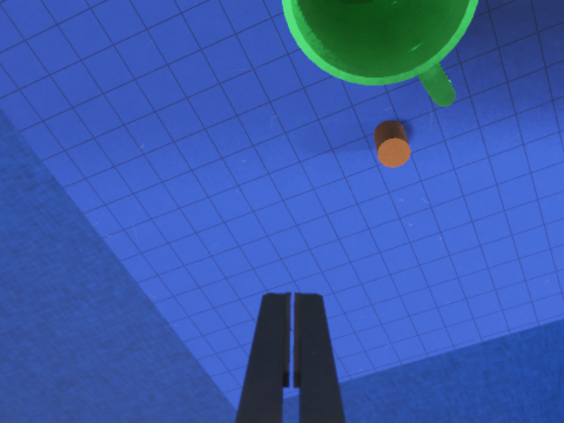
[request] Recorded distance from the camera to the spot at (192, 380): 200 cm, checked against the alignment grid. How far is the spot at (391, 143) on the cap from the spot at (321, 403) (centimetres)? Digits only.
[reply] 26
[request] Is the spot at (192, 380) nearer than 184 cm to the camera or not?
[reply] no
